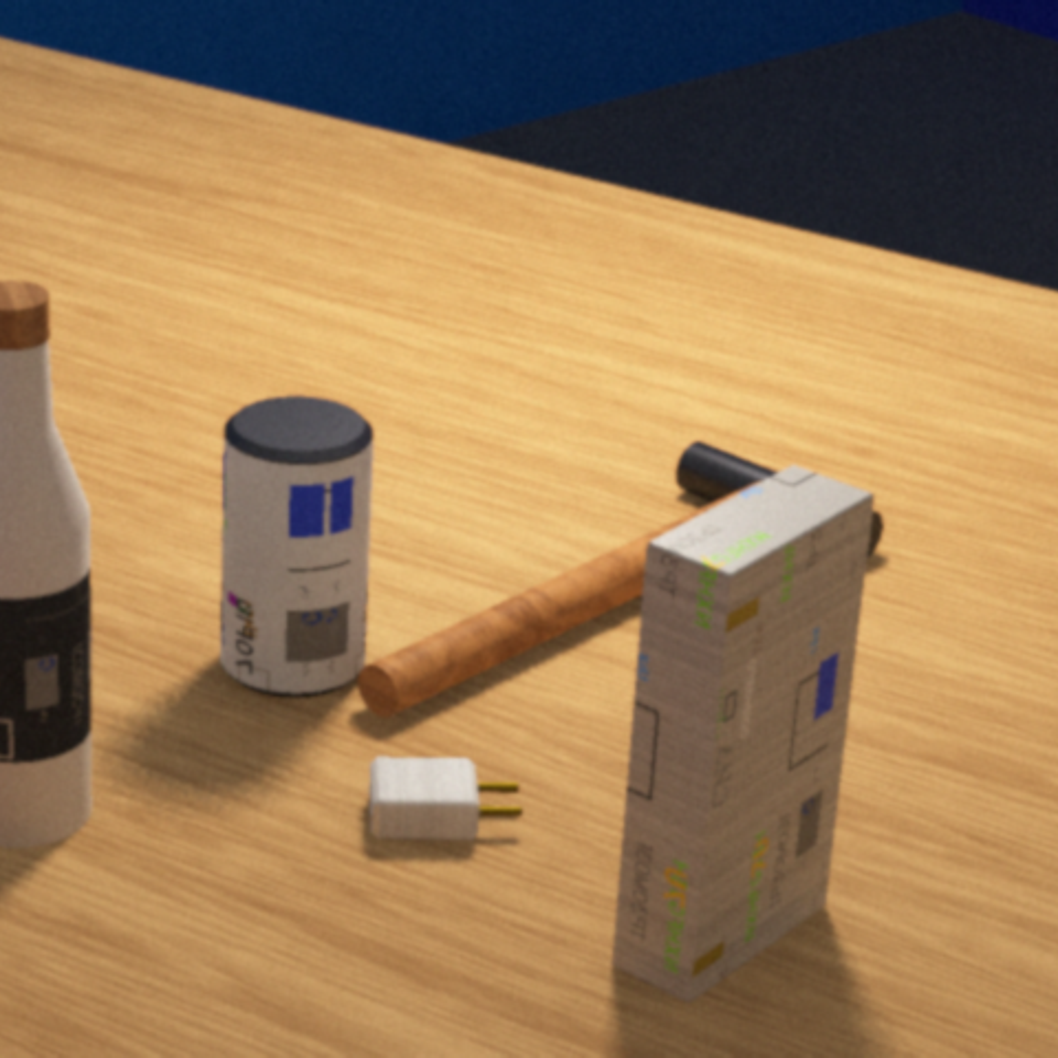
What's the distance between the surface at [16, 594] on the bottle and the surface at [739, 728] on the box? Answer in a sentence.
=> From the surface at [16, 594] on the bottle to the surface at [739, 728] on the box it is 288mm.
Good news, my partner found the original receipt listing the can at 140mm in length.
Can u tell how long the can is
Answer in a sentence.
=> The span of the can along its longest direction is 140mm.
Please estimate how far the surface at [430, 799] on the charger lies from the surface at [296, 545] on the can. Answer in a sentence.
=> Taking depth into account, the surface at [430, 799] on the charger and the surface at [296, 545] on the can are 146mm apart.
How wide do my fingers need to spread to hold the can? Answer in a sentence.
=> Width-wise, the can comes in at 67mm.
